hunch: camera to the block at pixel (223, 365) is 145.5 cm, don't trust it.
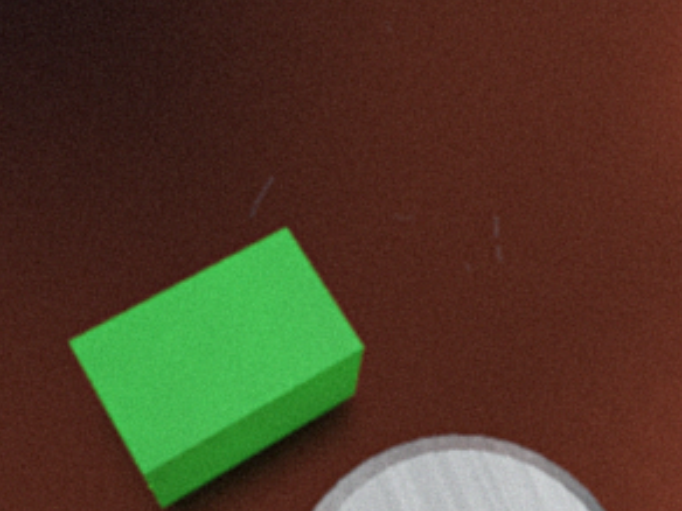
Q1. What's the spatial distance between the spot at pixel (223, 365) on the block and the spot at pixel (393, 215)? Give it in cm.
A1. roughly 9.5 cm

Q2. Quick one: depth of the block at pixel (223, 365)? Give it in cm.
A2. Depth: 30.9 cm.

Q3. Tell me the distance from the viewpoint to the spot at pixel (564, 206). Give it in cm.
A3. The spot at pixel (564, 206) sits about 38.3 cm away.

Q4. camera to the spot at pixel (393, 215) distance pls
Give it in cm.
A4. Approximately 37.9 cm.

